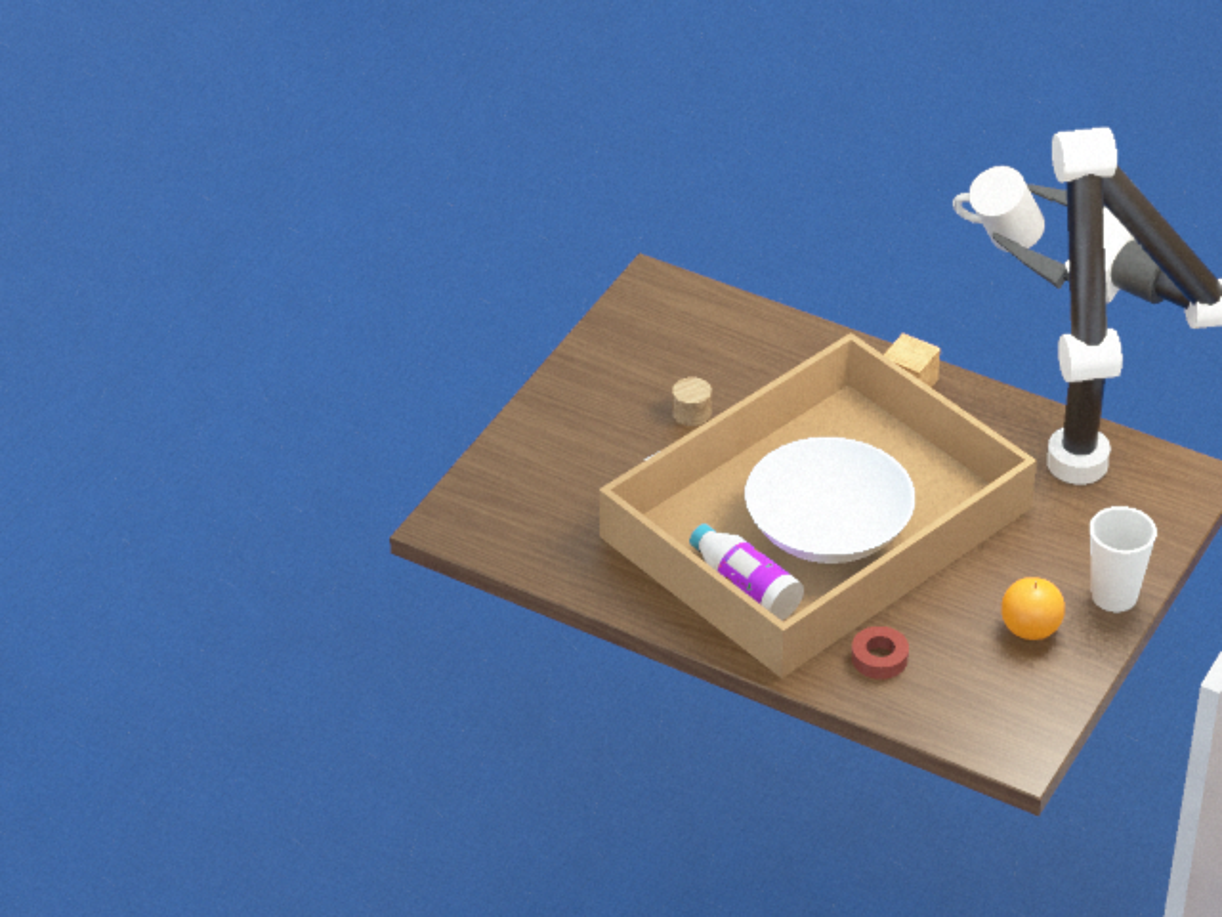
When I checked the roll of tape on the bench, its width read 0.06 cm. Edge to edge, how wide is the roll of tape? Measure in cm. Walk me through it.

0.06 cm can't be right, so I'll go by the picture.
Depth ~ 374.7 cm
Edge pixels: (852, 653), (907, 653)
Apparent size = 907 - 852 = 55 px
Focal length ~ 3410 px
Actual size = depth * apparent size / focal length = 374.7 * 55 / 3410 = 6.0 cm
